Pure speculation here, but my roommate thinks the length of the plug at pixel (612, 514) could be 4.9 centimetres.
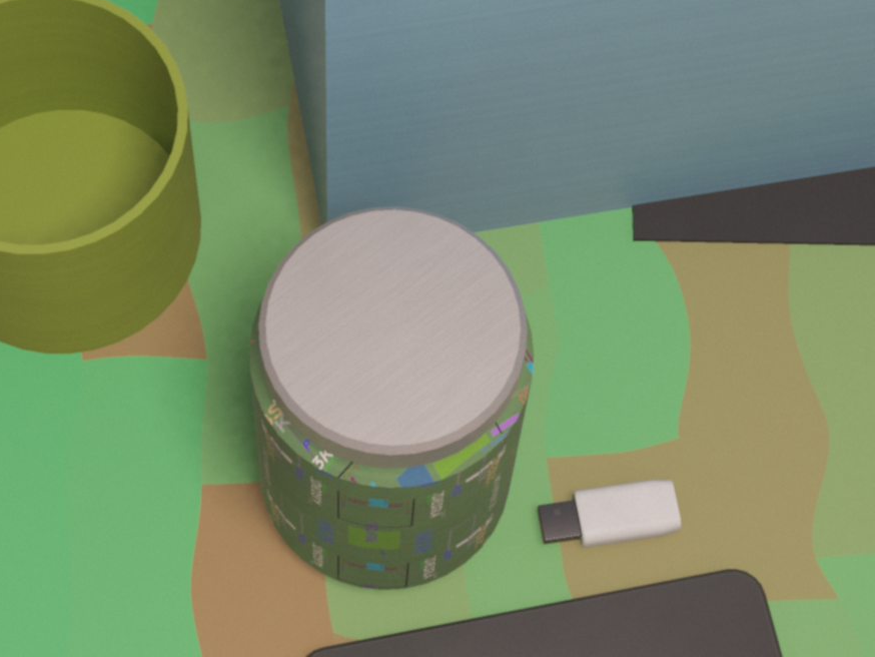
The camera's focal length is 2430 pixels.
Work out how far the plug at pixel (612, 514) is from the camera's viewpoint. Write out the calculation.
True size ~ 4.4 cm
Edge pixels: (540, 525), (676, 505)
Size in pixels = sqrt((676 - 540)**2 + (525 - 505)**2) = 137 px
Depth = focal length * true size / size in pixels = 2430 * 4.4 / 137 = 78.0 cm
